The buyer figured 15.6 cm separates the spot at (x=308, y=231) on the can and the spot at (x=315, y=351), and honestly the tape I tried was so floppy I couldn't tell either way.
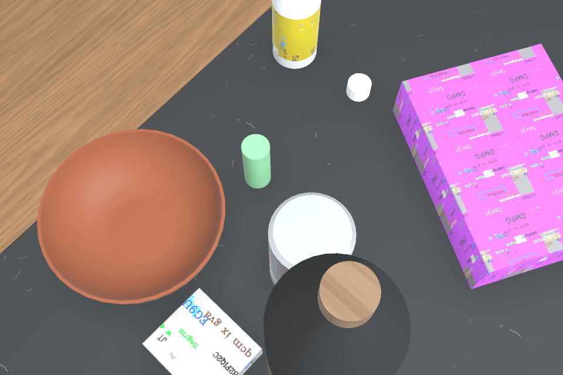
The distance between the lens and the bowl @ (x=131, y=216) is 65.8 cm.
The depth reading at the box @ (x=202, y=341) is 58.6 cm.
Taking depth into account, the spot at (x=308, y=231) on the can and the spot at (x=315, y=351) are 19.9 cm apart.
